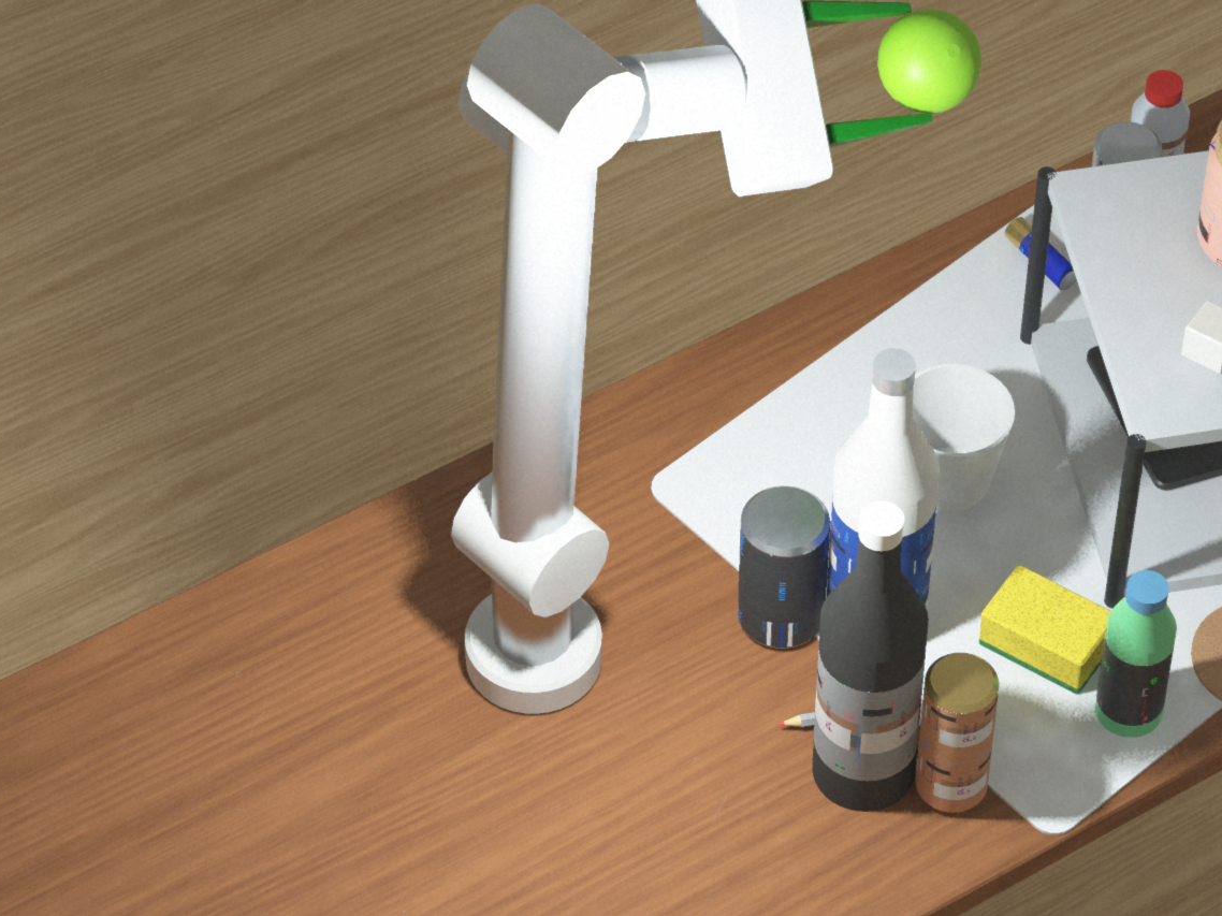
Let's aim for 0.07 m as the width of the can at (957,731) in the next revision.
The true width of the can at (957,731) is 0.05 m.
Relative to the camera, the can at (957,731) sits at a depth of 3.02 m.
